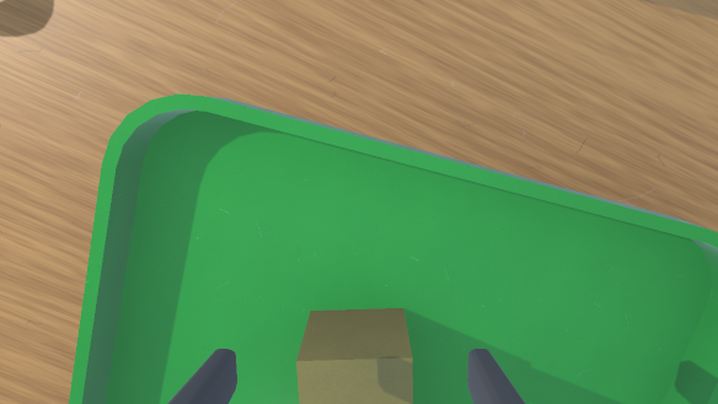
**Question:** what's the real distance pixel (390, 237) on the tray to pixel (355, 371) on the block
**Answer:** The Euclidean distance from pixel (390, 237) on the tray to pixel (355, 371) on the block measures 55 mm.

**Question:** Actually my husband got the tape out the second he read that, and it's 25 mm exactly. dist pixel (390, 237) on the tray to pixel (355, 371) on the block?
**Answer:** As the crow flies, pixel (390, 237) on the tray to pixel (355, 371) on the block is 25 mm.

